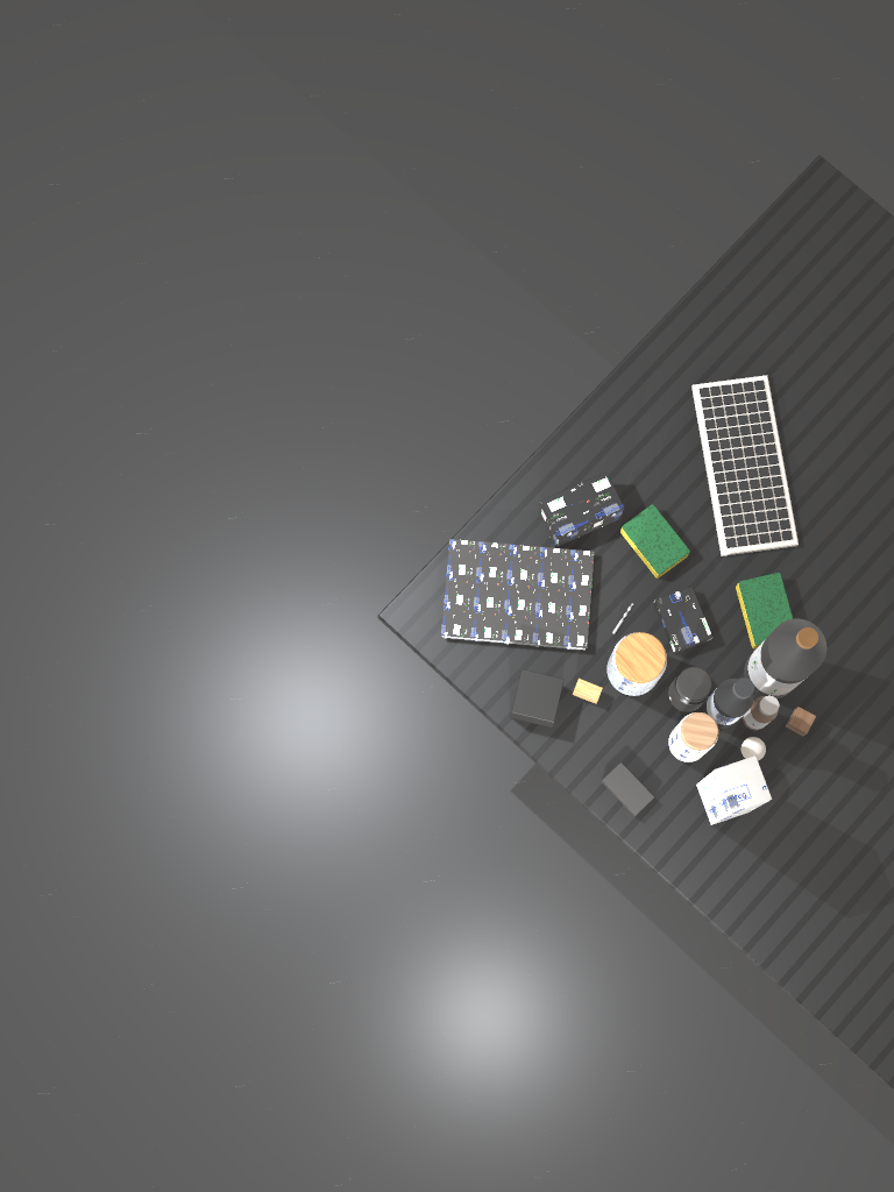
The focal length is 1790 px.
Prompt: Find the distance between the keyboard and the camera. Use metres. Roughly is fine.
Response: 3 m

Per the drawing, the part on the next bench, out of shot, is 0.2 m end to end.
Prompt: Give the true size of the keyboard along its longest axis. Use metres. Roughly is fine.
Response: 0.3 m

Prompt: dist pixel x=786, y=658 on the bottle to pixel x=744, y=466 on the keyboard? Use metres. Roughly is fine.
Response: 0.4 m

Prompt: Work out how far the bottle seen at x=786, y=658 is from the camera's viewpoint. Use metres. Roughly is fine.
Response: 2.7 m

